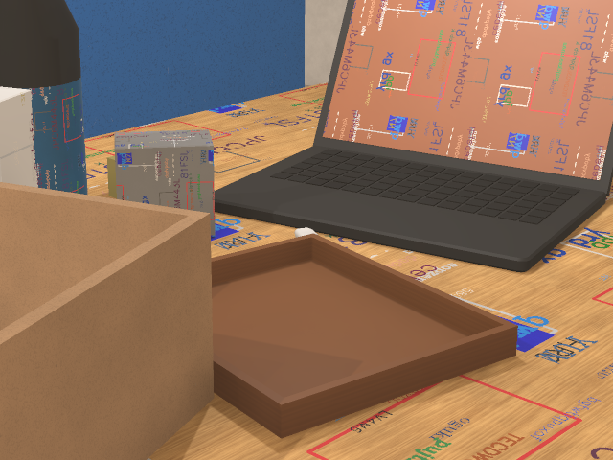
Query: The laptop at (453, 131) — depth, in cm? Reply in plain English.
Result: The z-distance from the camera to the laptop at (453, 131) is 119.9 cm.
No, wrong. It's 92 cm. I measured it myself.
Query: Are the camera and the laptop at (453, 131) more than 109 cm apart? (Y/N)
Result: N
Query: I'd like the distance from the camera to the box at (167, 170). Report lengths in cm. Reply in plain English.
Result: The camera depth at the box at (167, 170) is 77.4 cm.
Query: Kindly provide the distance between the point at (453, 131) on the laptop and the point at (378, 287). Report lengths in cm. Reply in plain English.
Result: The vector from the point at (453, 131) on the laptop to the point at (378, 287) has a length of 25.1 cm.
